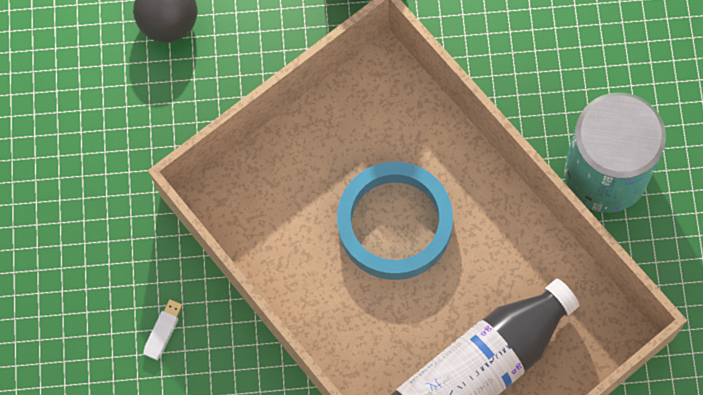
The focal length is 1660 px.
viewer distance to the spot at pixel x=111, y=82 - 1.49 m
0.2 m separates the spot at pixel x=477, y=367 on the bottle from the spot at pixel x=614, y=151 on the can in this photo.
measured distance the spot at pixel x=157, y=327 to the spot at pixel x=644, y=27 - 0.49 m
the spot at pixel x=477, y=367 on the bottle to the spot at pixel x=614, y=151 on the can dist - 0.2 m
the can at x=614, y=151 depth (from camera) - 1.3 m
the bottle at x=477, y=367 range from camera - 1.3 m
